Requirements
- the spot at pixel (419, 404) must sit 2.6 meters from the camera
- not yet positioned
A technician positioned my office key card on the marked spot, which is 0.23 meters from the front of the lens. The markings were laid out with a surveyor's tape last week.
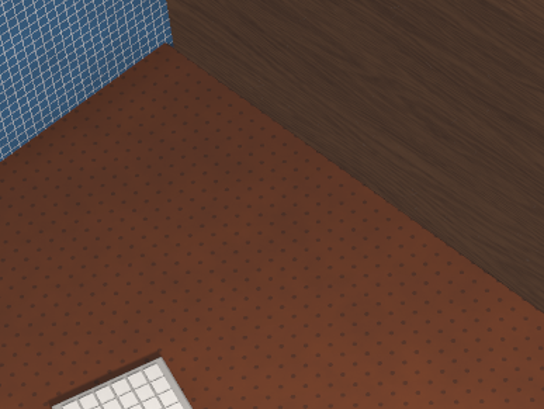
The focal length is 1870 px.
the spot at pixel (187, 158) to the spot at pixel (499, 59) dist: 1.24 meters
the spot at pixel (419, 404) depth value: 1.97 meters
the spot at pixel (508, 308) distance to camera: 2.04 meters
